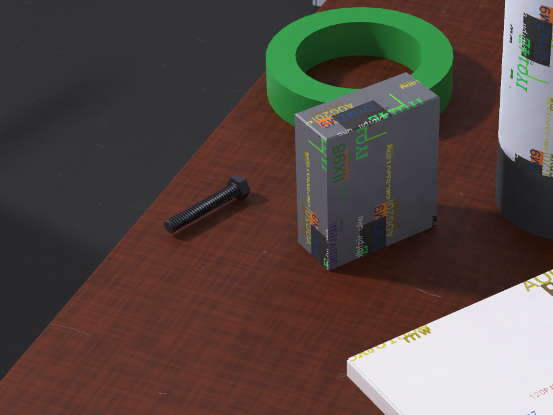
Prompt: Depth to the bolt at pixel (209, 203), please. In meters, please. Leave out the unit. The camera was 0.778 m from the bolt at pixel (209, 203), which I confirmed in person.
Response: 0.778

